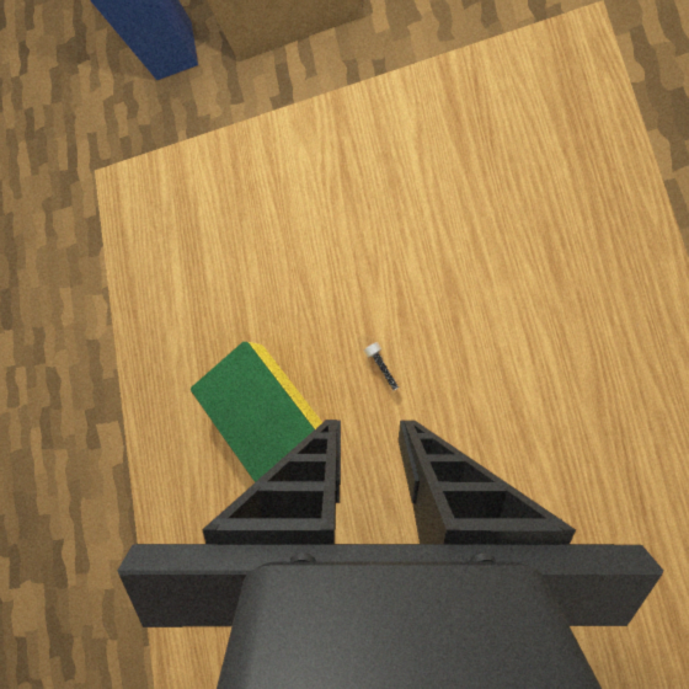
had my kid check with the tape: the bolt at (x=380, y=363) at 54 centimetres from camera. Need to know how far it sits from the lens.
54 centimetres

